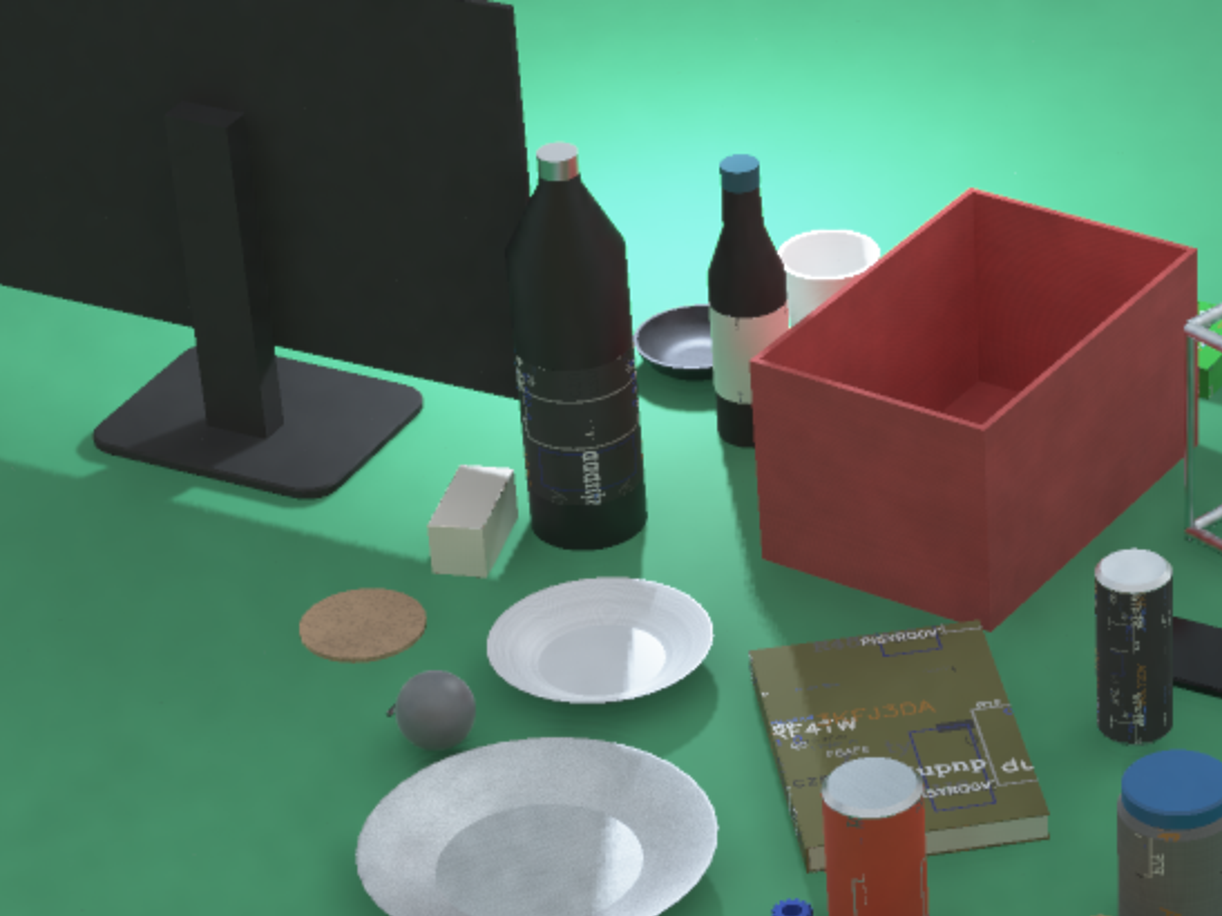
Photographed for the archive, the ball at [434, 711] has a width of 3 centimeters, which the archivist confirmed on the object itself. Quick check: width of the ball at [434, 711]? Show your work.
Physical span = 3.0 cm (from the question)
So the width is 3.0 cm.
